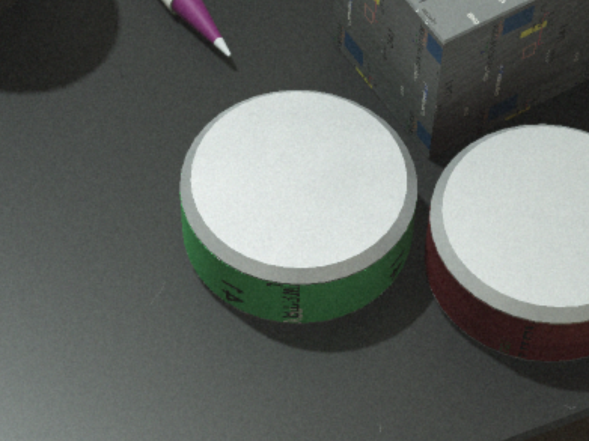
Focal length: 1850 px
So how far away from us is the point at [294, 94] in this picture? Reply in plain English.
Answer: The camera is separated from the point at [294, 94] by 68 cm.
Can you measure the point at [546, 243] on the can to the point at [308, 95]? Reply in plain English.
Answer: The point at [546, 243] on the can and the point at [308, 95] are 10.5 cm apart.
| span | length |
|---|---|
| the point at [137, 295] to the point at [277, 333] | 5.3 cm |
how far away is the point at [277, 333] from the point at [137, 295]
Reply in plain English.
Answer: The straight-line distance between the point at [137, 295] and the point at [277, 333] is 5.3 cm.
